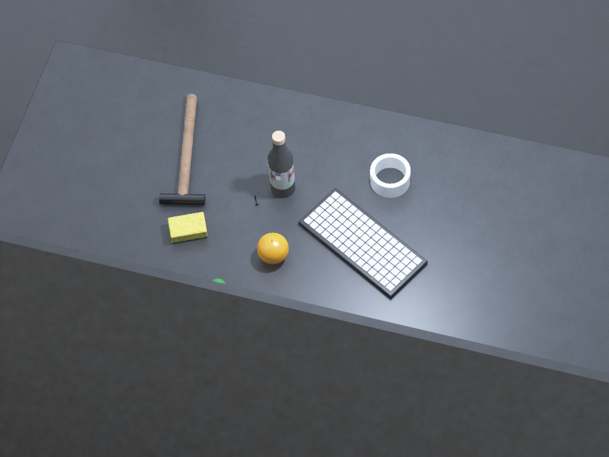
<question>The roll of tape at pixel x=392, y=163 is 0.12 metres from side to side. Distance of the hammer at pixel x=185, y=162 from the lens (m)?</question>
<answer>5.45 metres.</answer>
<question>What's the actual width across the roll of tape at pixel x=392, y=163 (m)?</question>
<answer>0.12 metres.</answer>
